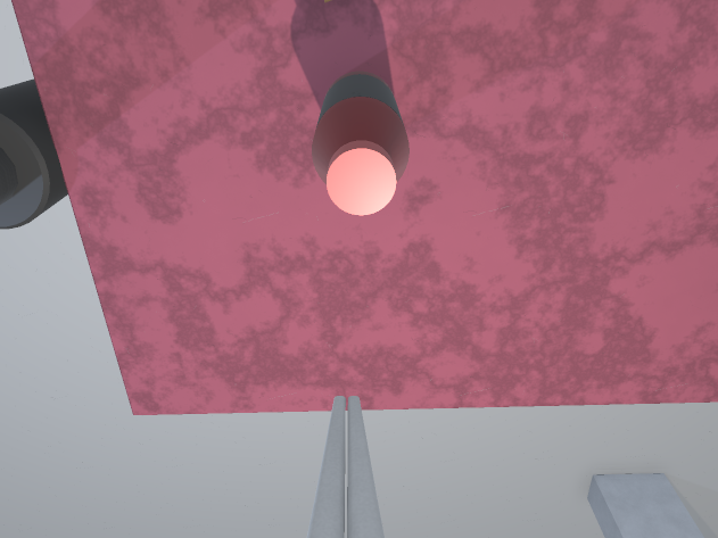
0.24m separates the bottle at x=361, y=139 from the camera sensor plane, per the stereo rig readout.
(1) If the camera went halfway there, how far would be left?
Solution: It works out to 0.12m.
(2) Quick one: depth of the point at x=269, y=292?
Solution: The point at x=269, y=292 is at a depth of 0.434m.
